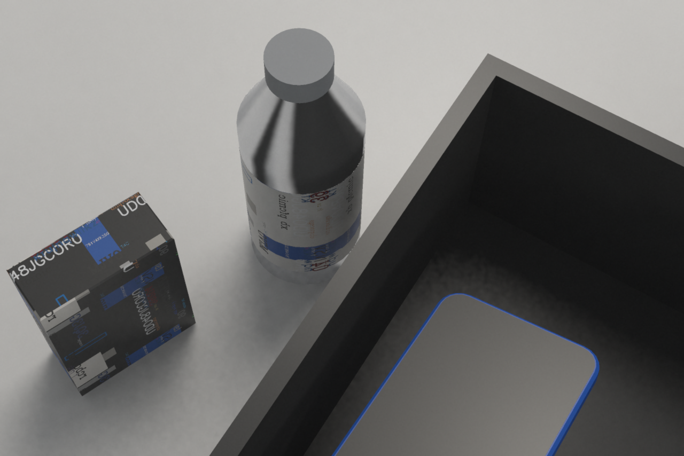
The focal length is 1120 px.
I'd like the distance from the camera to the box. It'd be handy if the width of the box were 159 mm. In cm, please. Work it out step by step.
Actual span ≈ 7.0 cm
Opposite edges: (42, 334), (177, 253)
Apparent span = √((177 - 42)² + (334 - 253)²) = 157 px
Depth = focal length × actual span / apparent span = 1120 × 7.0 / 157 = 49.9 cm
